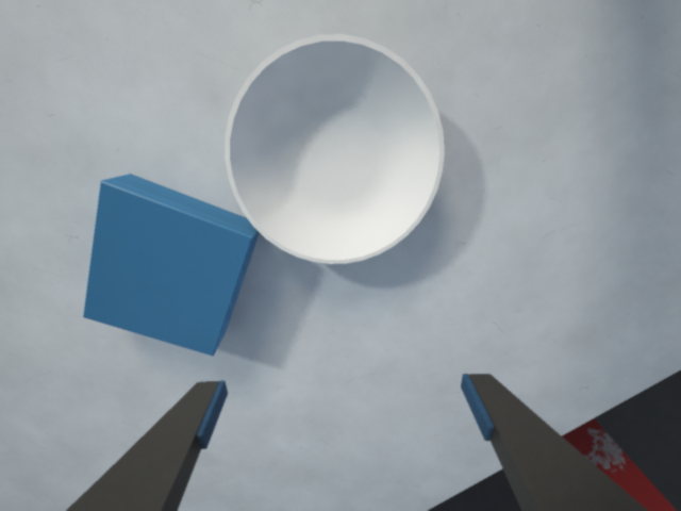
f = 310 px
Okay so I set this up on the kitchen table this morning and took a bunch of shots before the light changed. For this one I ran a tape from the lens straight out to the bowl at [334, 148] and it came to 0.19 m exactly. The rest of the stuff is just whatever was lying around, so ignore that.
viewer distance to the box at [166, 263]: 0.19 m.
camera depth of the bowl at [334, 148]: 0.19 m.
